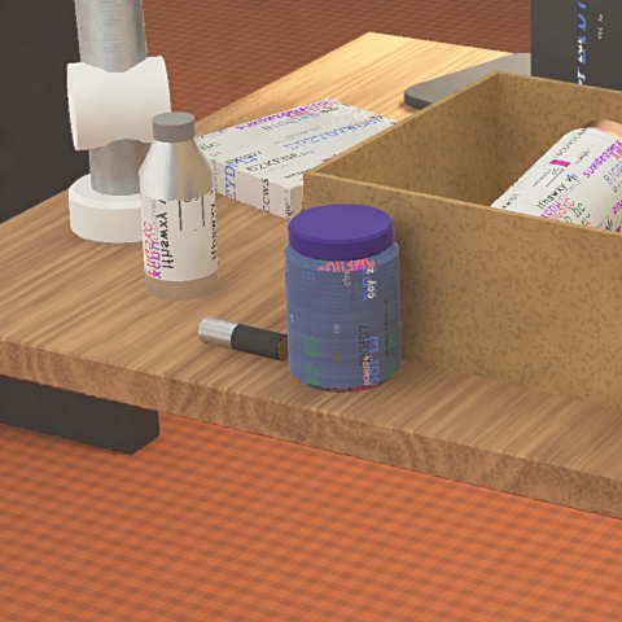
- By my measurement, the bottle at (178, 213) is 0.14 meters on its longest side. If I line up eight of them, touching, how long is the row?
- 1.12 meters
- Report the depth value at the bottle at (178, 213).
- Approximately 1.88 meters
